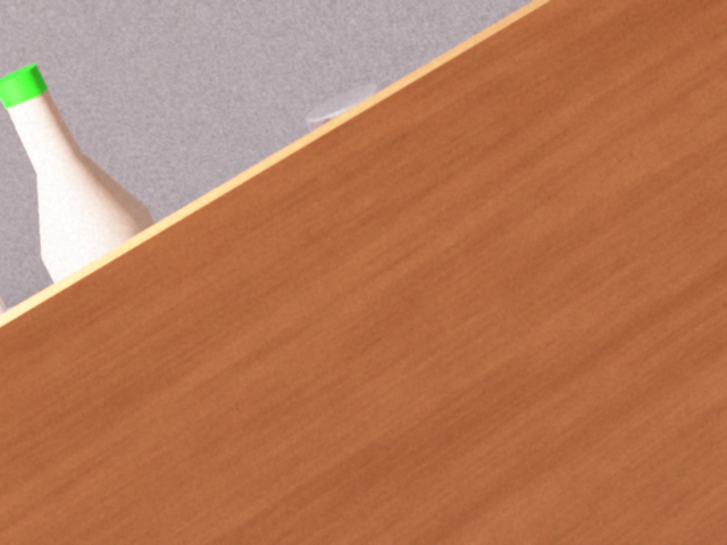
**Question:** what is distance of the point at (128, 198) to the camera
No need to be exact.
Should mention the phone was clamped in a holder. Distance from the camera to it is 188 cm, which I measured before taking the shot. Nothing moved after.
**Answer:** The stated value is 188 cm.

